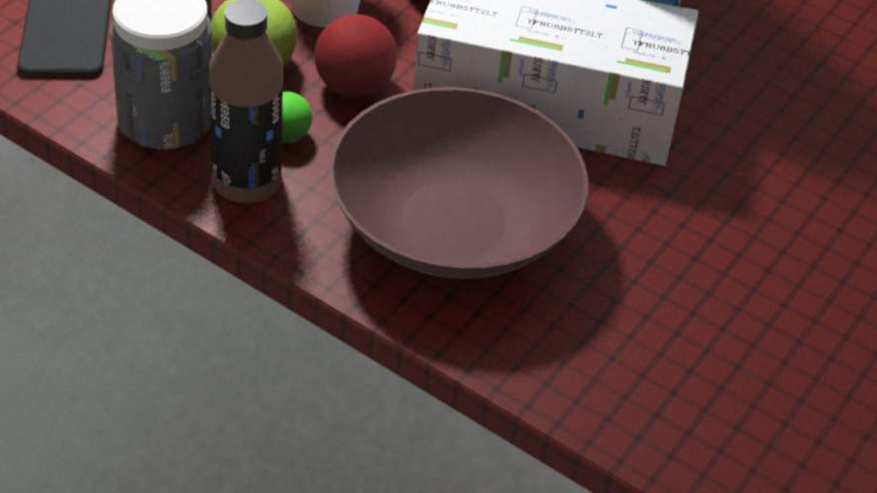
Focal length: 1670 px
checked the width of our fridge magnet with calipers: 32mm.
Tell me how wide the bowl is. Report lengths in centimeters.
19 cm.
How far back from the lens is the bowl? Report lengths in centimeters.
128 cm.
